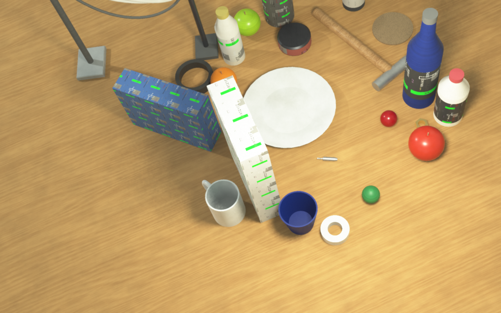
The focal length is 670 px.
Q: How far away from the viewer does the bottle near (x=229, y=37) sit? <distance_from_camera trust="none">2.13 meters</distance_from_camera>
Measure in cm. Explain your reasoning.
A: Real size ≈ 5.6 cm
Endpoints: (217, 38), (239, 32)
Apparent size = √((239 − 217)² + (38 − 32)²) = 23 px
Depth = focal length × real size ÷ apparent size = 670 × 5.6 ÷ 23 = 163.1 cm
